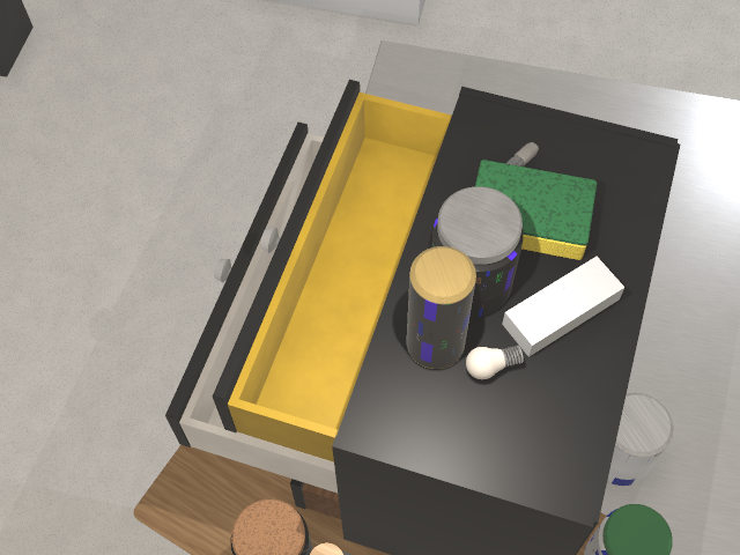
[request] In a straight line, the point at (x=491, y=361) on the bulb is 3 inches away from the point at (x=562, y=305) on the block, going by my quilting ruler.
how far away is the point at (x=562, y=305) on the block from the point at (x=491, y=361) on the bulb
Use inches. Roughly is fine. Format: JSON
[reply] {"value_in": 3}
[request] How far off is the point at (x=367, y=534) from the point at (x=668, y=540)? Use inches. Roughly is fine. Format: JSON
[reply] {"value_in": 11}
